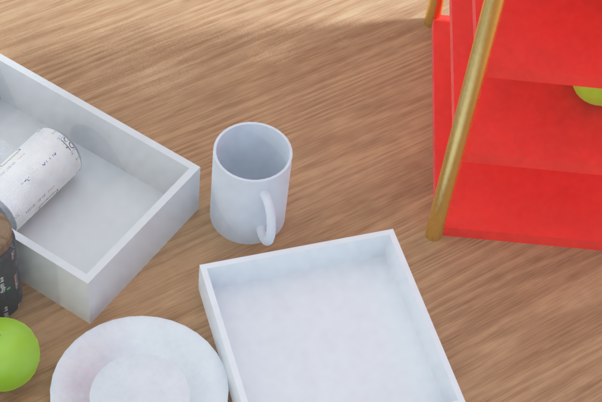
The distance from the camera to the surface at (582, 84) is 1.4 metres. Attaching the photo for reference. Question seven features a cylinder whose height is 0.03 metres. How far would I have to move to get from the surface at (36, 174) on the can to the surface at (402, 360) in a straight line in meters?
About 0.46 metres
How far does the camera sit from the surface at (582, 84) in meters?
1.4 metres
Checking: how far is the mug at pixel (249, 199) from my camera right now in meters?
About 1.51 metres
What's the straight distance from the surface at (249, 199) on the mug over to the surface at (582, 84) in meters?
About 0.38 metres
